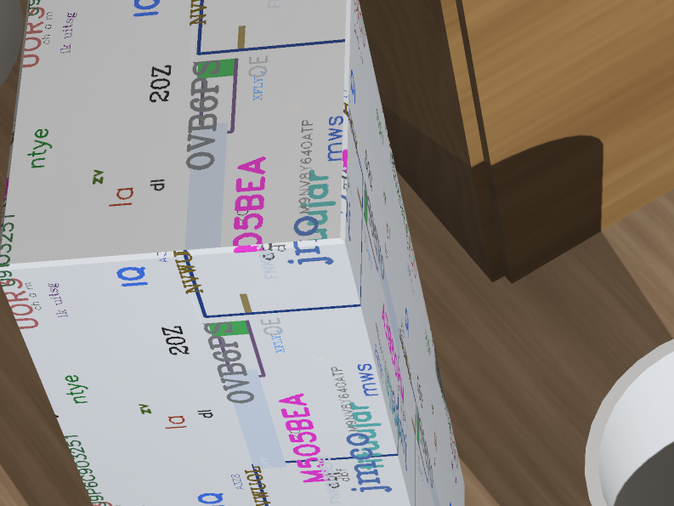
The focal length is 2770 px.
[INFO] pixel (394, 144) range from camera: 76 cm
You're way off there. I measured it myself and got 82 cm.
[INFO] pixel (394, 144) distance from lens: 82 cm
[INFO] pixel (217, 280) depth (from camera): 56 cm
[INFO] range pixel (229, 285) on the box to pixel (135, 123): 4 cm
